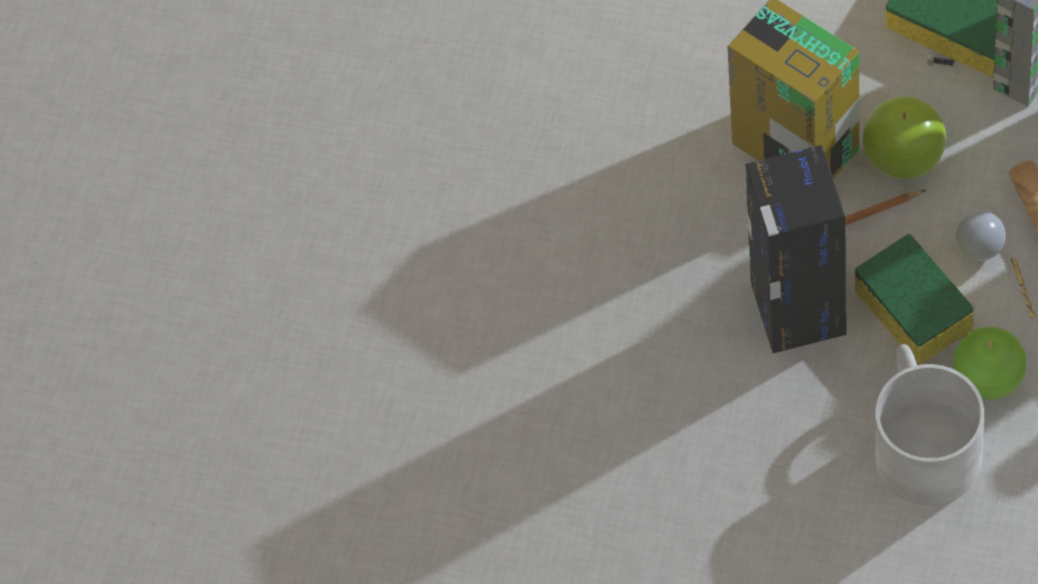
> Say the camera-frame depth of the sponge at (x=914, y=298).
Roughly 3.77 meters from the viewpoint.
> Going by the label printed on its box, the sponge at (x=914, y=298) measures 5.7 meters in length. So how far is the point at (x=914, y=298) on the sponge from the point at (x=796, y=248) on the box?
Close to 0.17 meters.
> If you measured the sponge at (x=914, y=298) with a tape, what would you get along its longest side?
About 0.1 meters, going by the photo. Is 5.7 meters a typo?
